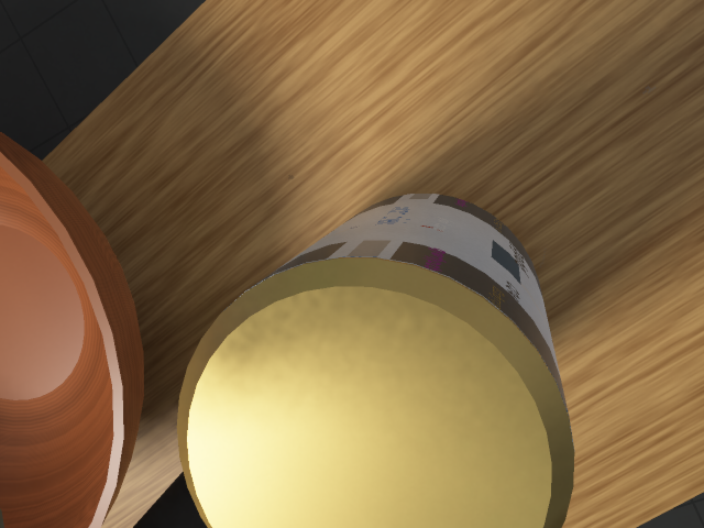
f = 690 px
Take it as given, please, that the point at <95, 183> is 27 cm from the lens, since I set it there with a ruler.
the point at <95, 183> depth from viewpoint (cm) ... 27
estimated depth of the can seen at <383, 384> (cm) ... 13
